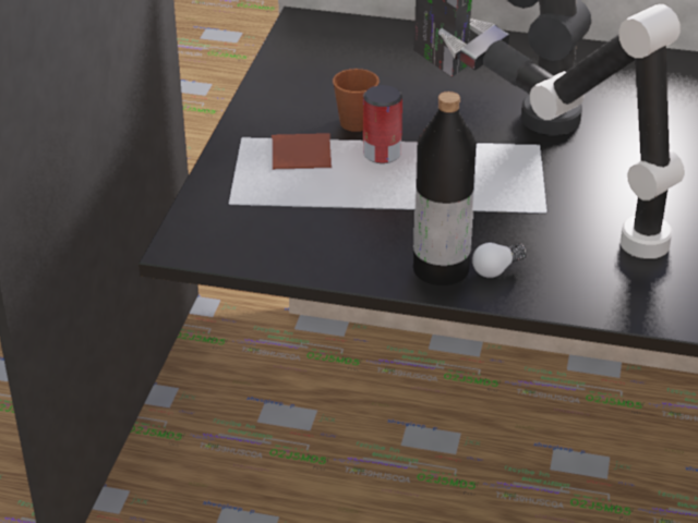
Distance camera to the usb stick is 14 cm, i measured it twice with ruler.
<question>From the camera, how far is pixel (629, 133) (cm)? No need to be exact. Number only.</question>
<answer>257</answer>
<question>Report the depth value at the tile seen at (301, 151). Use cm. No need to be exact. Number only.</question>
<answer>251</answer>
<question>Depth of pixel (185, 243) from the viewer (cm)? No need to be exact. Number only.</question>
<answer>232</answer>
